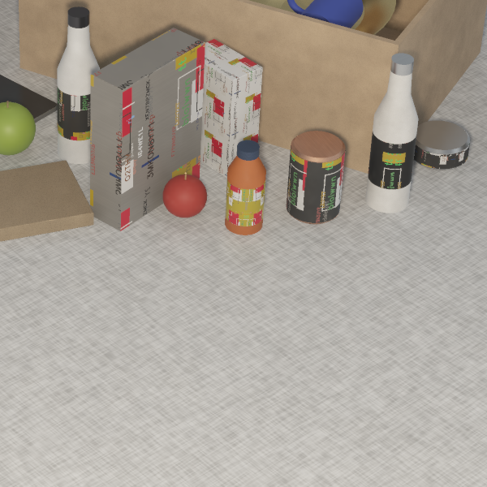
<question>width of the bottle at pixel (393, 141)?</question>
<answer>Roughly 0.06 m.</answer>
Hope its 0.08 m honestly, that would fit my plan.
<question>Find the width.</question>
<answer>Roughly 0.06 m.</answer>
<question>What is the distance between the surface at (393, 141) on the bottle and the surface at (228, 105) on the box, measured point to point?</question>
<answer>Roughly 0.23 m.</answer>
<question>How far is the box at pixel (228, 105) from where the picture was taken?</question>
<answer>Roughly 2.69 m.</answer>
